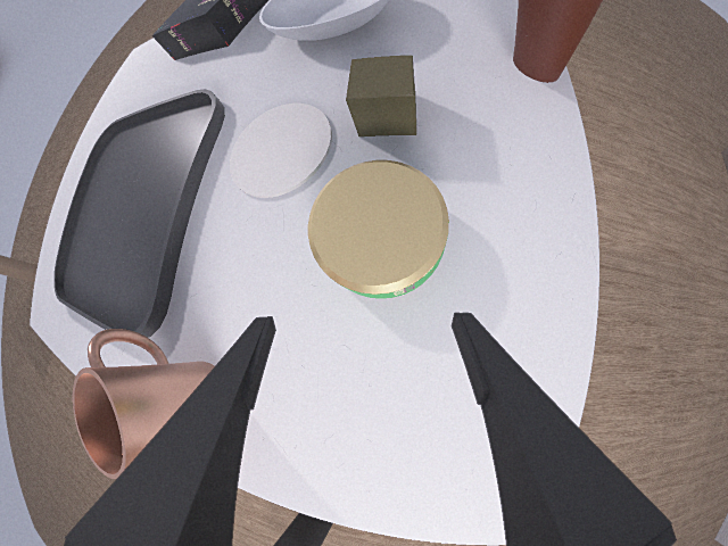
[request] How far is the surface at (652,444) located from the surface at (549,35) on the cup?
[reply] Close to 1222 mm.
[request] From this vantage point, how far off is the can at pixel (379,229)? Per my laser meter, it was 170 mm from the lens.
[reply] Based on your figure, 170 mm.
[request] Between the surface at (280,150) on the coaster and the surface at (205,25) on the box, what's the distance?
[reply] It comes to 264 mm.
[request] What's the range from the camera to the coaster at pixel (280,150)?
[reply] It's 233 mm away.
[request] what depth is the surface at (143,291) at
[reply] 239 mm from the camera.
